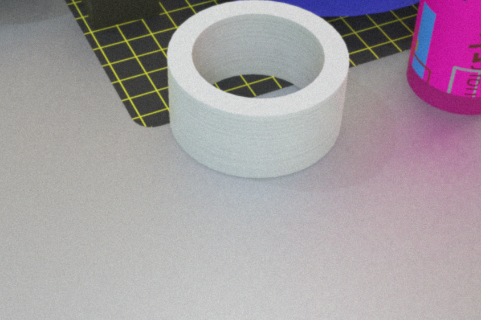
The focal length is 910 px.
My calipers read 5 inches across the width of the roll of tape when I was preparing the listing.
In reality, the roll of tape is 5 inches wide.
